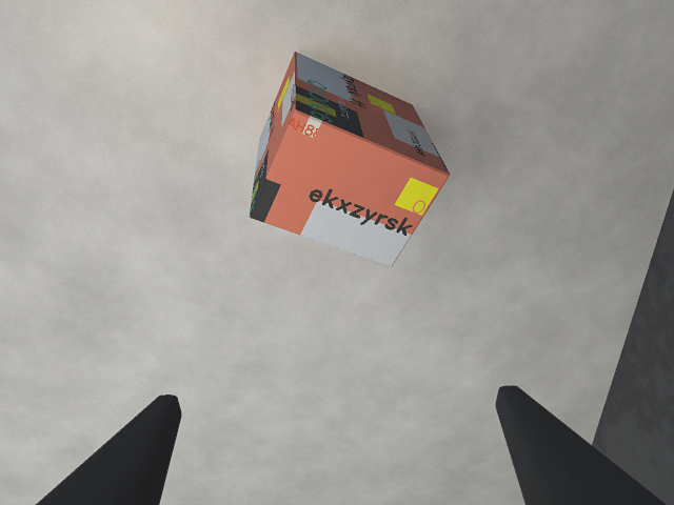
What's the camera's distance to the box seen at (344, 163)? around 210 millimetres
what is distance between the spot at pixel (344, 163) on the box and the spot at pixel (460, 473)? around 388 millimetres
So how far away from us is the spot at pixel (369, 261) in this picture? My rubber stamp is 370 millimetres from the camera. around 344 millimetres
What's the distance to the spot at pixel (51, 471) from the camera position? around 448 millimetres
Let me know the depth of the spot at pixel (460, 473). around 493 millimetres
